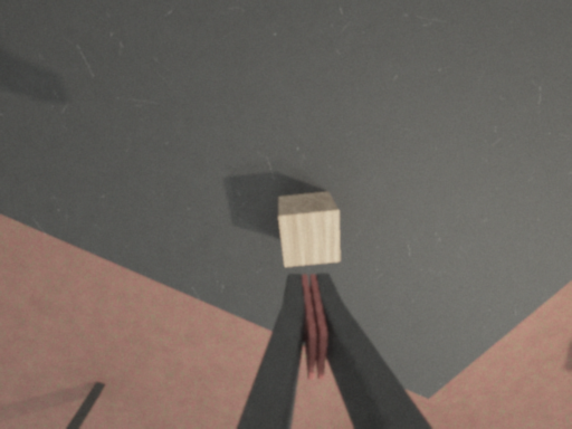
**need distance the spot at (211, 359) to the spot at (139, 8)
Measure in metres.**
1.356 meters

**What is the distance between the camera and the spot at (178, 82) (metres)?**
0.227 meters

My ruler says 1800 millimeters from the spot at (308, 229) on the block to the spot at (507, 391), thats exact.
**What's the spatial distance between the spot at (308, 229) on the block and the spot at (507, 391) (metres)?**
1.8 meters

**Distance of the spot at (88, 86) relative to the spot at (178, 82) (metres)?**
0.074 meters

